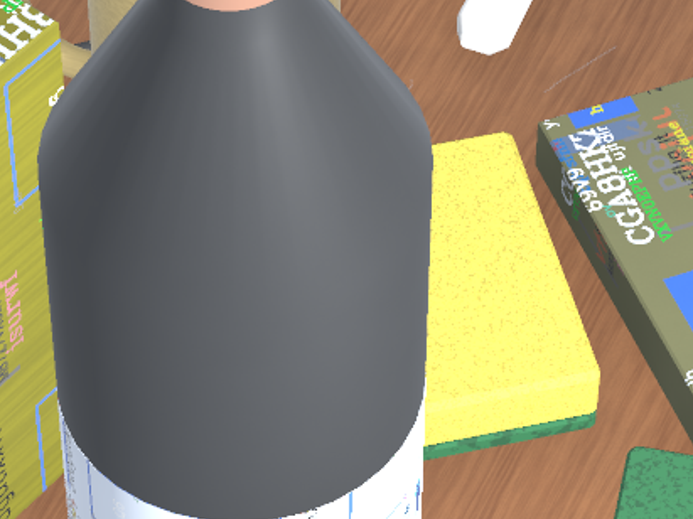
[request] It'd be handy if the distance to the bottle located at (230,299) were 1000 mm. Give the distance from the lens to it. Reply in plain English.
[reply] The bottle located at (230,299) is at a depth of 787 mm.
